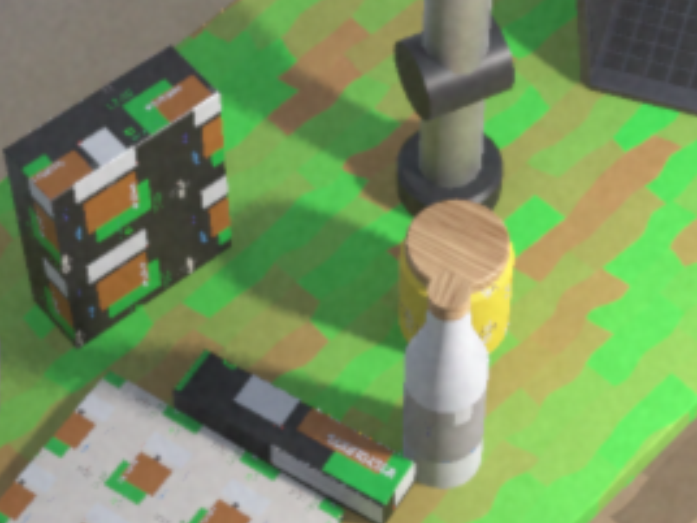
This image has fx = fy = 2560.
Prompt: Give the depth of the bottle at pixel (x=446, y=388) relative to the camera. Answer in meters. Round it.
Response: 1.8 m

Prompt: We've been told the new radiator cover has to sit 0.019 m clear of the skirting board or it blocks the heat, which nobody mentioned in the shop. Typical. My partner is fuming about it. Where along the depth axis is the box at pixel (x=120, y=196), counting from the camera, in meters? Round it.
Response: 1.9 m

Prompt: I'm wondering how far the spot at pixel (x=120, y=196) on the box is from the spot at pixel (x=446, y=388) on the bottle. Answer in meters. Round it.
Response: 0.3 m

